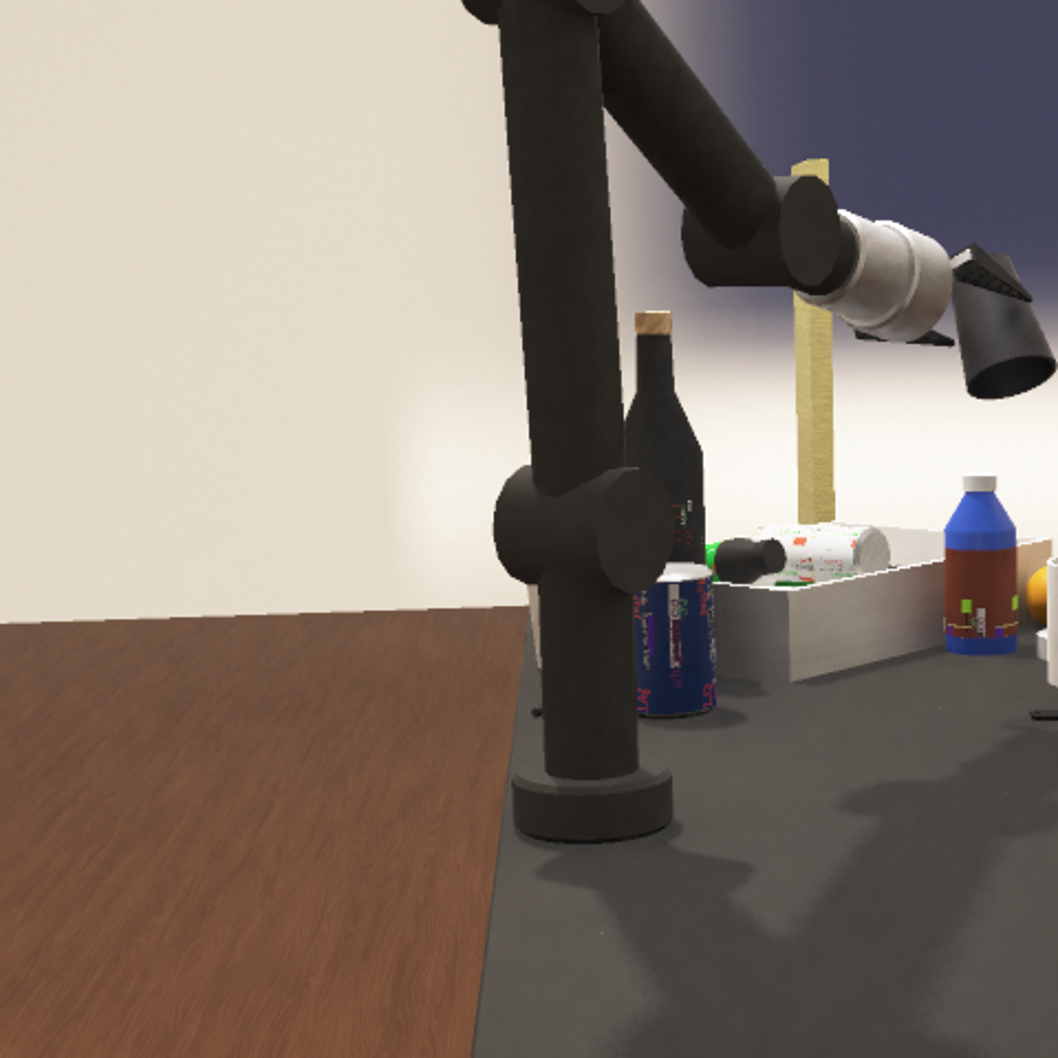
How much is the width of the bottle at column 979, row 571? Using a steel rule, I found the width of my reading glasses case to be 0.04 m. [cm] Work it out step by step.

Distance from the camera ≈ 188.9 cm
Edge pixels: (944, 564), (1015, 564)
Apparent span = 1015 - 944 = 71 px
Focal length ≈ 2210 px
Physical span = distance from the camera * apparent span / focal length = 188.9 * 71 / 2210 = 6.1 cm
